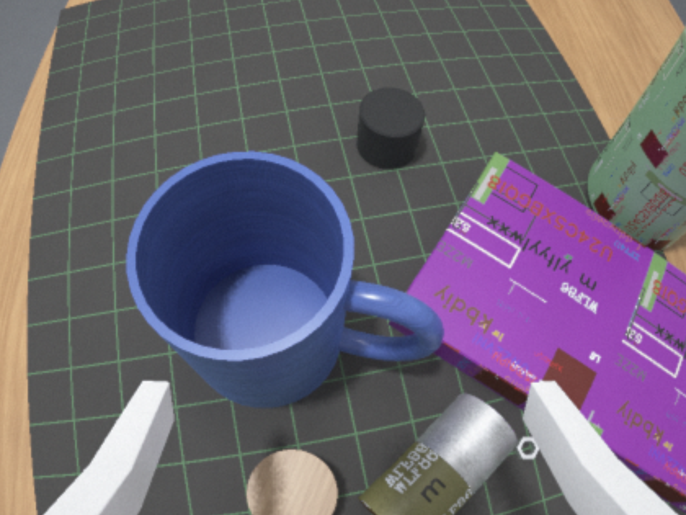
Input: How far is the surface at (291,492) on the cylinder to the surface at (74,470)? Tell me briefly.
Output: Looks like 10.6 centimetres.
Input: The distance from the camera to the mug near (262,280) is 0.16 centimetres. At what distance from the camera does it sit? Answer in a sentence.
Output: I think there's been a mix-up: it looks like 24.7 centimetres, not 0.16 centimetres.
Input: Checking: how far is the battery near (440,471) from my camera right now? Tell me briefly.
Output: Looks like 18.7 centimetres.
